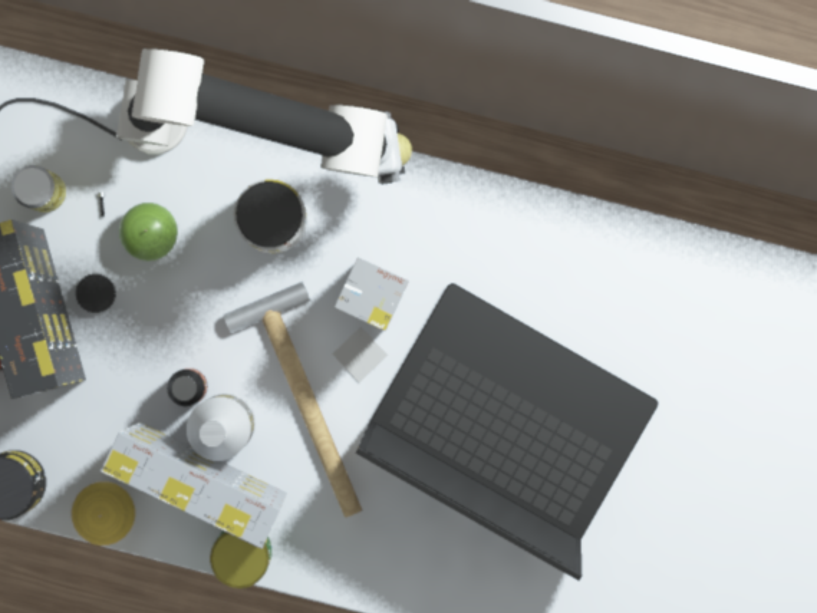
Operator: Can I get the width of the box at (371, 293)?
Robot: Around 0.07 m across.
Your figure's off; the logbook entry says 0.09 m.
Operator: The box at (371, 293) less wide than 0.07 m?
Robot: no
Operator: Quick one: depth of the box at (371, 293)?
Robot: It's 4.12 m away.
